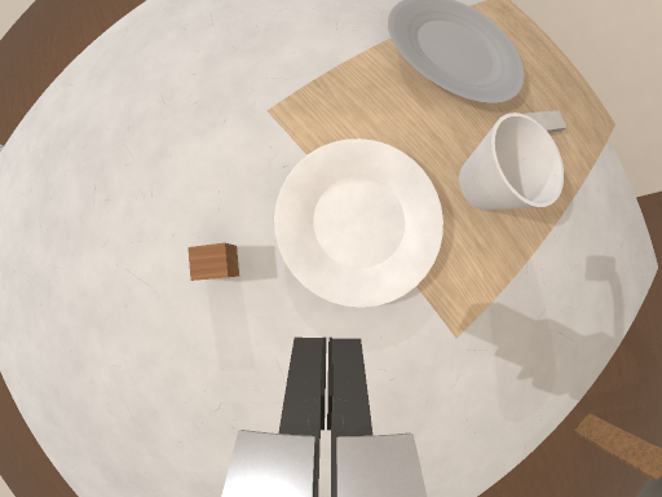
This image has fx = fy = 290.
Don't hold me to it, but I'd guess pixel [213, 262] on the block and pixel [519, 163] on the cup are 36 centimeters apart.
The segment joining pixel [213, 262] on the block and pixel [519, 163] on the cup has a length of 27.9 centimeters.
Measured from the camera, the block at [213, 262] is 20.7 centimeters away.
